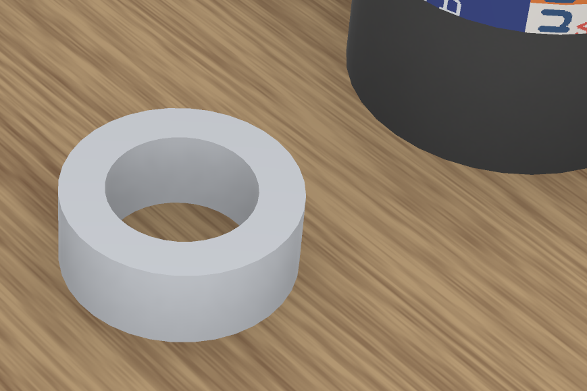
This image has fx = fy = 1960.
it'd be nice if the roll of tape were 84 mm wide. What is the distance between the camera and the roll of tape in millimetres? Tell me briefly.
The depth is 386 mm.
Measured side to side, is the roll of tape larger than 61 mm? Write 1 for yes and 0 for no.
0
